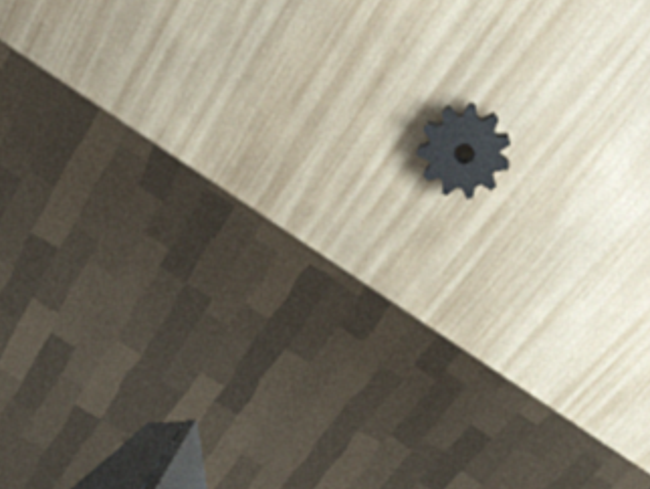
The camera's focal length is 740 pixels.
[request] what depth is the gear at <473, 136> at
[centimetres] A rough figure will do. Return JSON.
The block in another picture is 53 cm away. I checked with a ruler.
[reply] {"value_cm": 36}
